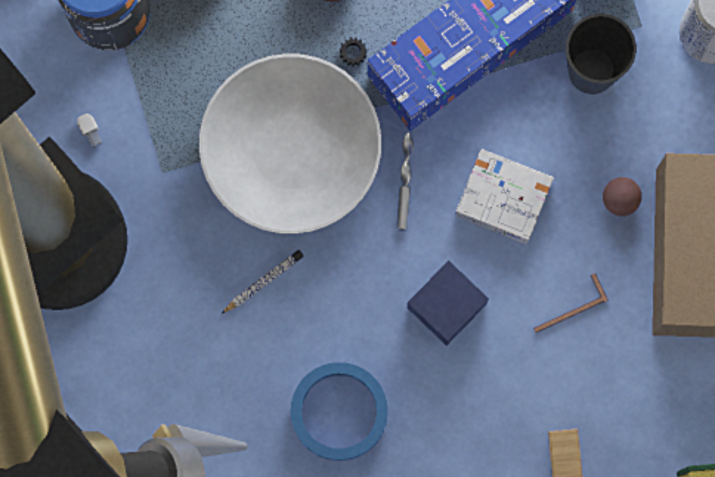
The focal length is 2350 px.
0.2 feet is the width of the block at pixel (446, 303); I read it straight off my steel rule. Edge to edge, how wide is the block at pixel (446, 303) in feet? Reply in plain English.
The width of the block at pixel (446, 303) is 0.2 feet.
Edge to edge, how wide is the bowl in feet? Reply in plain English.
Edge to edge, the bowl spans 0.6 feet.
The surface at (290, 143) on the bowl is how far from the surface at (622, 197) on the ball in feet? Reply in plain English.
Taking depth into account, the surface at (622, 197) on the ball and the surface at (290, 143) on the bowl are 1.1 feet apart.
